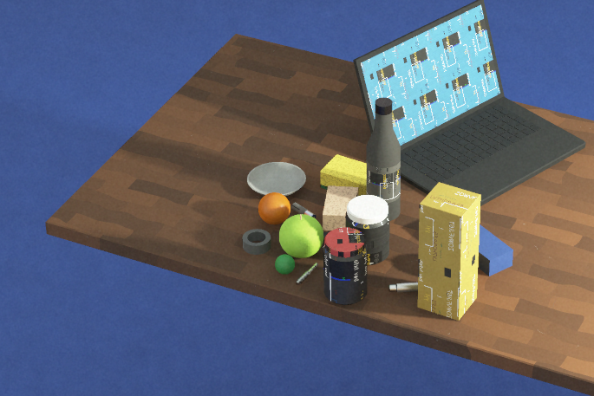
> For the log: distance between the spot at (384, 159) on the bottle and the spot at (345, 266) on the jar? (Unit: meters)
0.25 meters
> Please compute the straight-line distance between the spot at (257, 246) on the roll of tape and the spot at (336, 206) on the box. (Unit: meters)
0.17 meters
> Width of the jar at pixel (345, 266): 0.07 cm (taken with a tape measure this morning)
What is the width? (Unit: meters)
That 0.07 cm doesn't fit this picture. I'd estimate 0.07 meters.
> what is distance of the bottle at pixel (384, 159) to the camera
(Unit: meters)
3.41 meters
